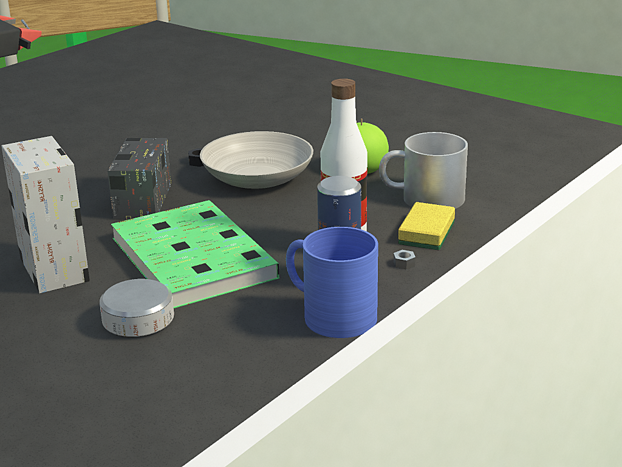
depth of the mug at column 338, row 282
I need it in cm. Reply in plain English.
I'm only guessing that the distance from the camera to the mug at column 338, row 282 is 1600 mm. Estimated at 115.3 centimeters.
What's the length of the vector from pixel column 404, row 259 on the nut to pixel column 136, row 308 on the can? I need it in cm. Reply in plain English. My estimate is 35.2 centimeters.
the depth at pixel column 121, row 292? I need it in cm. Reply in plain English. It's roughly 121.9 centimeters from the lens.
